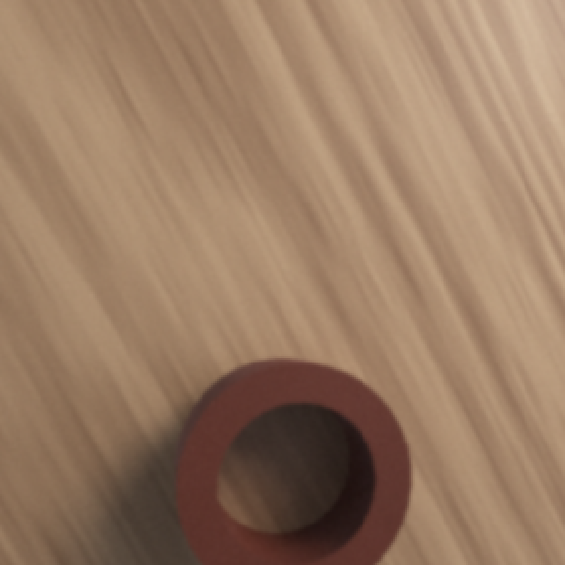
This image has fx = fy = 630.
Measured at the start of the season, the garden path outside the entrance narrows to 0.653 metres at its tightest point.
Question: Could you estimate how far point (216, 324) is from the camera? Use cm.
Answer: 14

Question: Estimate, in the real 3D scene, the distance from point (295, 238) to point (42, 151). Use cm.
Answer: 5.7

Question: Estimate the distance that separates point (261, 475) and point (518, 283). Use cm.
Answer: 7.8

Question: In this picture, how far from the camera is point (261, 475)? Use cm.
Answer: 14

